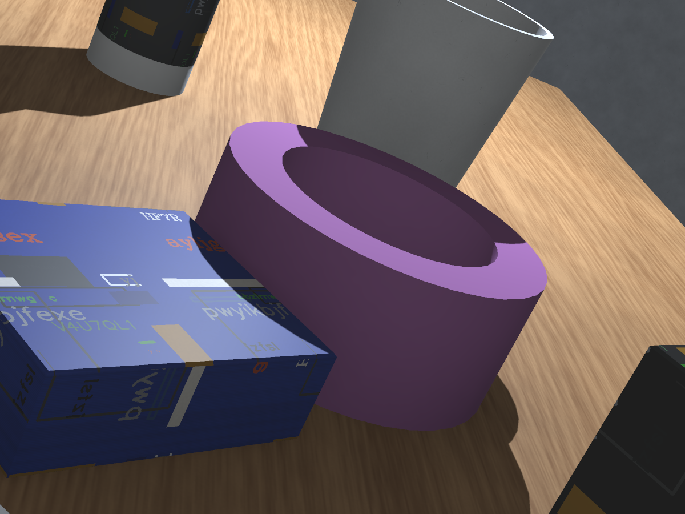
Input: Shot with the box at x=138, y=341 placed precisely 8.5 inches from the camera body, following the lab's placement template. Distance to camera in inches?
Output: 8.5 inches
